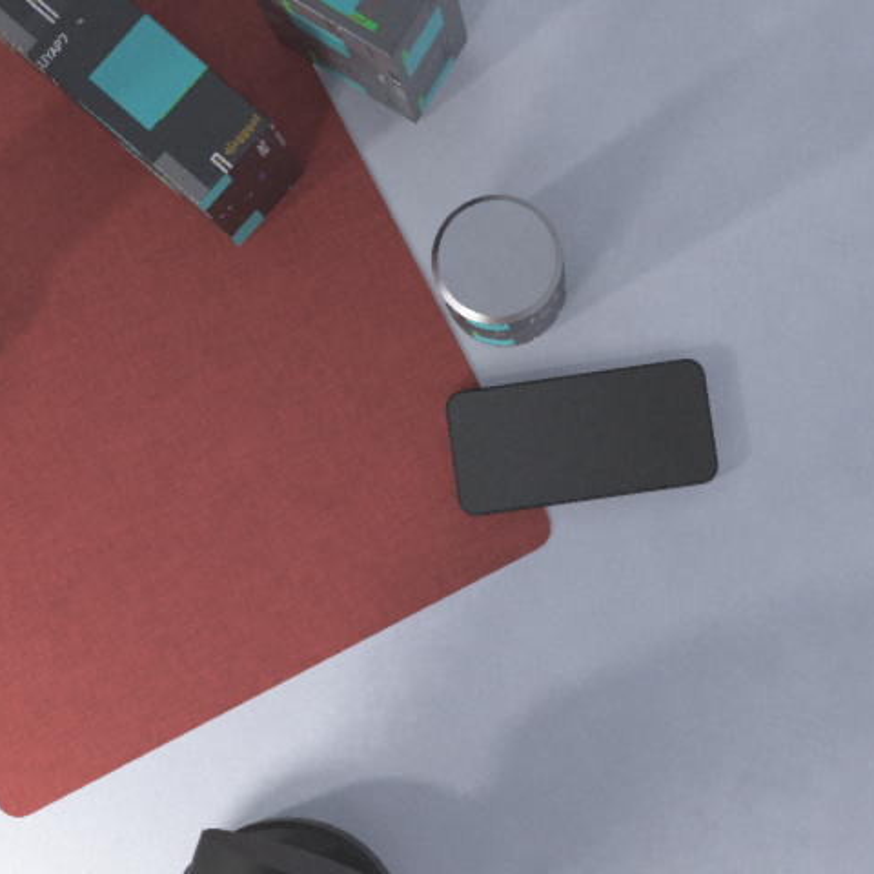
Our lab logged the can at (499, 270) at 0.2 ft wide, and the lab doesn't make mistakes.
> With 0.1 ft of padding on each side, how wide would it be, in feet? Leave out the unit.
0.4
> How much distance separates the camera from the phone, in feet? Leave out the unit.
3.9
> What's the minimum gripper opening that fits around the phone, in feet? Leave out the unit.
0.2
